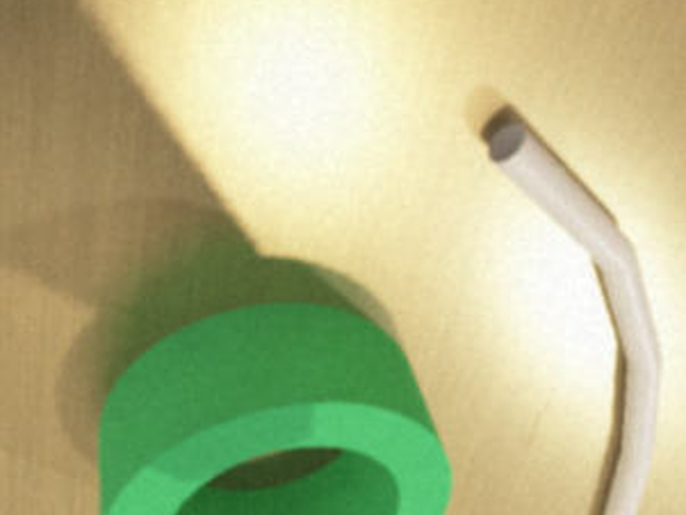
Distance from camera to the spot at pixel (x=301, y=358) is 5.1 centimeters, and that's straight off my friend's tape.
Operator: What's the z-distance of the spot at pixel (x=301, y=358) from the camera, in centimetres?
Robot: 5.1 centimeters
